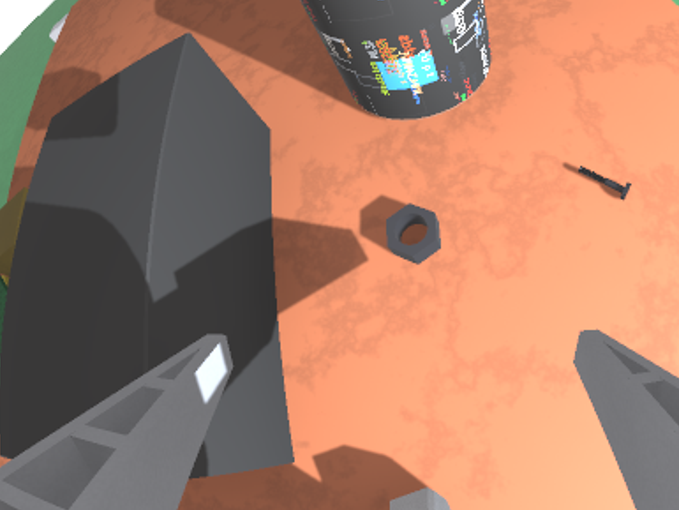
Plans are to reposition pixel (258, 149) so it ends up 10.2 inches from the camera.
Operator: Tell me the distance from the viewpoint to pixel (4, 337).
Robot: About 5.5 inches
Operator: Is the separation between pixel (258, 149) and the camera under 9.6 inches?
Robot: Yes
